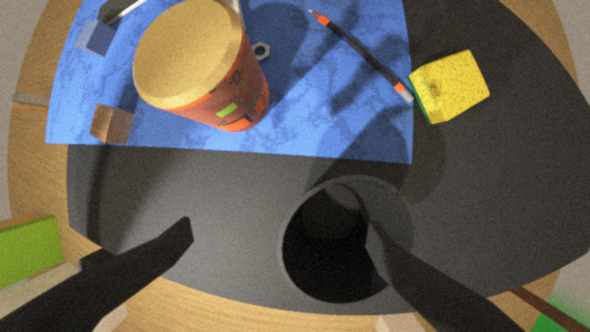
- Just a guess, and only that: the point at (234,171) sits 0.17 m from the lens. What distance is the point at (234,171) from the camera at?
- ~0.21 m
